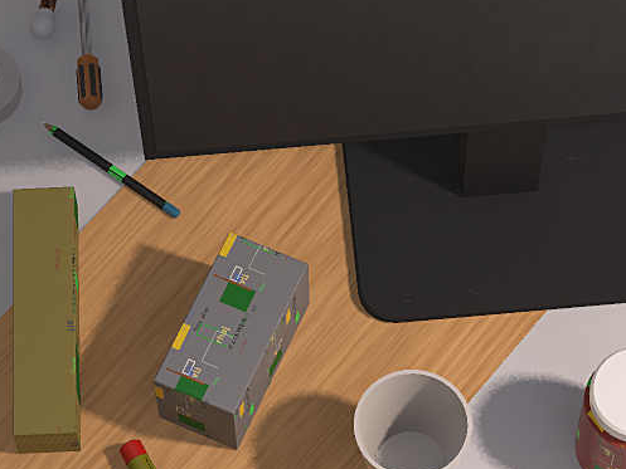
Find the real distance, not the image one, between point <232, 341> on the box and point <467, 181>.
0.22 meters.
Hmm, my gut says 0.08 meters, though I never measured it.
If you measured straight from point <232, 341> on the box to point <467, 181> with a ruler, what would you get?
0.22 meters.
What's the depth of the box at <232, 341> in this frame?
1.95 meters.
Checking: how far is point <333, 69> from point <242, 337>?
0.22 meters.
